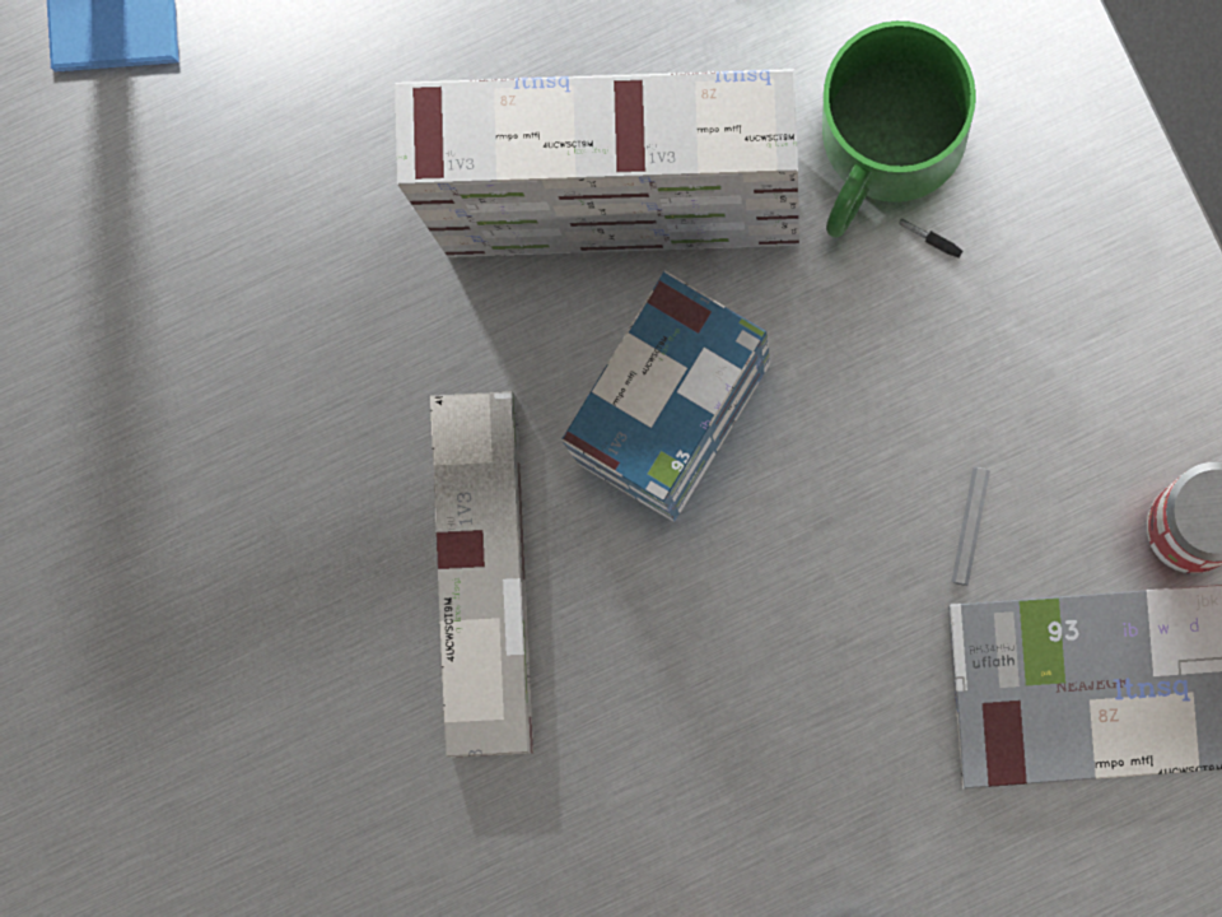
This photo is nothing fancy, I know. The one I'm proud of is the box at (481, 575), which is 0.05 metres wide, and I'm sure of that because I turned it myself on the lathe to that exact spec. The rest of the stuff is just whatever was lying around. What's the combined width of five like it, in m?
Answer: 0.25 metres
